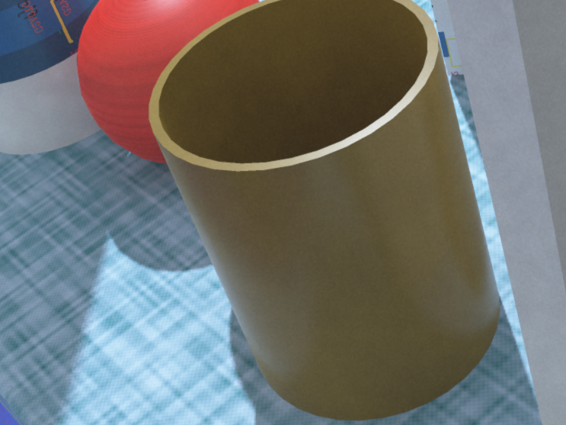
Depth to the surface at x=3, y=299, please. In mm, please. 471 mm
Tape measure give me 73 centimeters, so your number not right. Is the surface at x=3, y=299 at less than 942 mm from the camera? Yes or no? Yes
